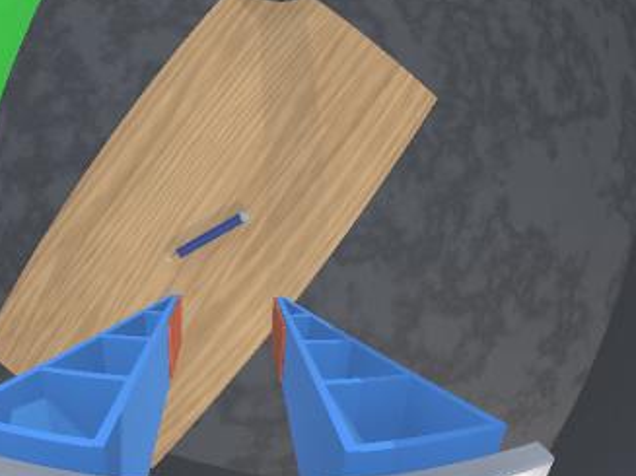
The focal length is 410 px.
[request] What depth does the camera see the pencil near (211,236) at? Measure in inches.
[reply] The range from the camera to the pencil near (211,236) is 14.7 inches.
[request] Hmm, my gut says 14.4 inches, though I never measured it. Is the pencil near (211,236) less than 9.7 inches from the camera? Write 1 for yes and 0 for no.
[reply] 0
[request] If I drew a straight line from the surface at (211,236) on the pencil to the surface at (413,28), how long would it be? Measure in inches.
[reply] The segment joining the surface at (211,236) on the pencil and the surface at (413,28) has a length of 12.4 inches.
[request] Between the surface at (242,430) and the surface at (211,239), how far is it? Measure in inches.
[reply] Measured in 3D, the distance from the surface at (211,239) to the surface at (242,430) is 8.7 inches.
